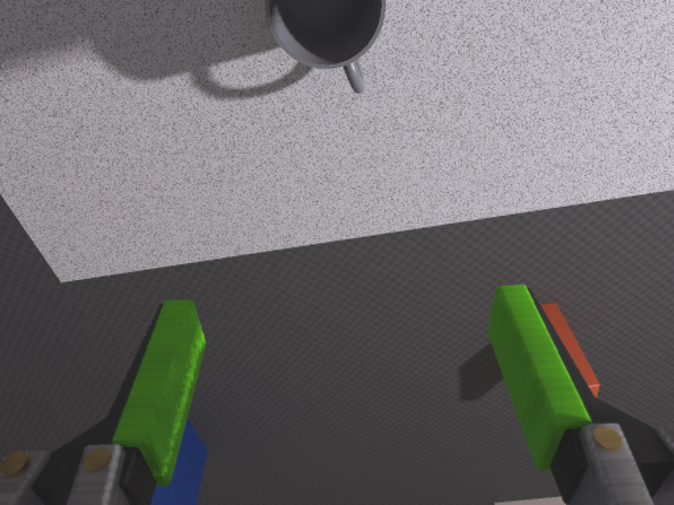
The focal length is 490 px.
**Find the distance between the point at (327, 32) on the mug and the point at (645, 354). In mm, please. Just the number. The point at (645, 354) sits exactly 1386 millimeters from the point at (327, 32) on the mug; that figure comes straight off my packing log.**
1386

